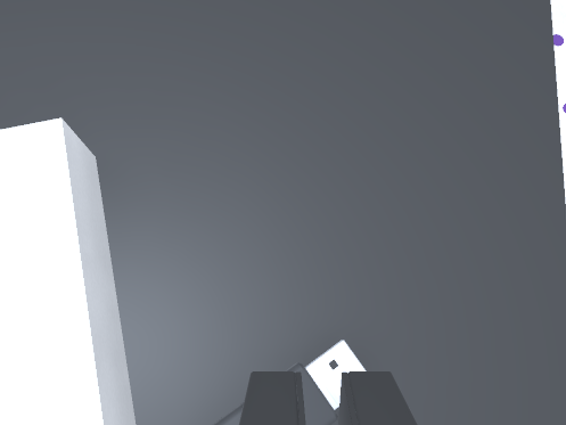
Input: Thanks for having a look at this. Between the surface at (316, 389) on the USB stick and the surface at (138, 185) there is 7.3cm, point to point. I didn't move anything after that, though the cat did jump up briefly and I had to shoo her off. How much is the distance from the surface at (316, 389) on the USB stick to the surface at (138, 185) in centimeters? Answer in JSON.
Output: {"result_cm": 7.3}
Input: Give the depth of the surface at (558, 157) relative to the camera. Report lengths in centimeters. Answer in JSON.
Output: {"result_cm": 15.7}
